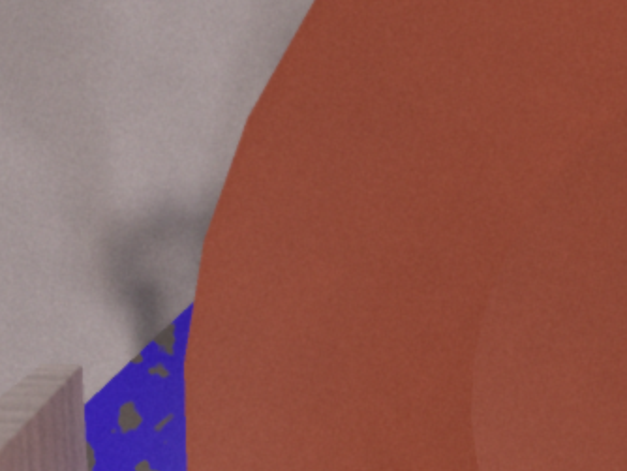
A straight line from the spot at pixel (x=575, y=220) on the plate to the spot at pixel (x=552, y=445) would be 0.046 m long.
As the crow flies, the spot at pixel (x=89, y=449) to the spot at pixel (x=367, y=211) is 0.079 m.
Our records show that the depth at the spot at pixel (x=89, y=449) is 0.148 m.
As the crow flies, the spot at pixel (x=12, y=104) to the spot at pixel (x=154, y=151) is 0.029 m.
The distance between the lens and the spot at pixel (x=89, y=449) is 0.148 m.
